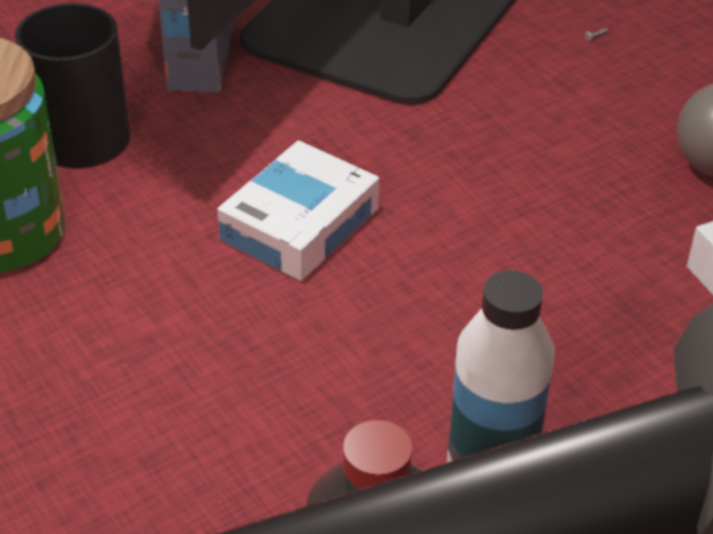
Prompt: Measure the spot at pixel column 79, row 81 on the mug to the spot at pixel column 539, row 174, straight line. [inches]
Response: about 12.7 inches

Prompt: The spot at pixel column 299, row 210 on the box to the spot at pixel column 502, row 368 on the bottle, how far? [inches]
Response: about 9.7 inches

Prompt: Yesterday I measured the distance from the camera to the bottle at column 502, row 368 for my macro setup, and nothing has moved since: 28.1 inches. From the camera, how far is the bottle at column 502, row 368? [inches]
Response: 28.1 inches

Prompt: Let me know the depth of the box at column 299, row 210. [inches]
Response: about 36 inches

